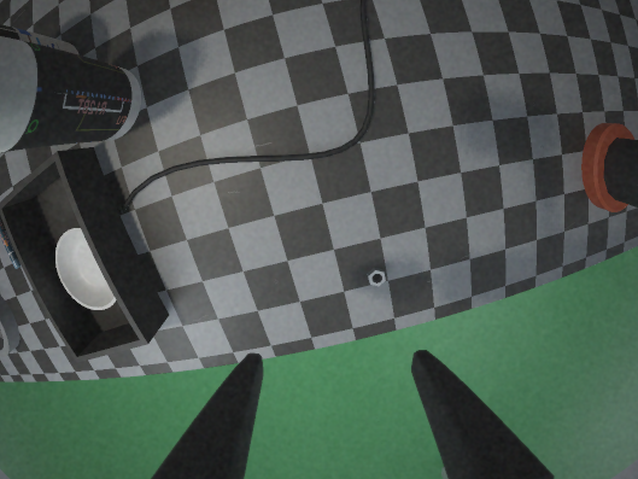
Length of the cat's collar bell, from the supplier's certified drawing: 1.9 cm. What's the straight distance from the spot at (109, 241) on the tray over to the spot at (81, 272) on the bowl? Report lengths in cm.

7.2

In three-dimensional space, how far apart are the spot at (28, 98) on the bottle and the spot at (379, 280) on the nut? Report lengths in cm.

26.5

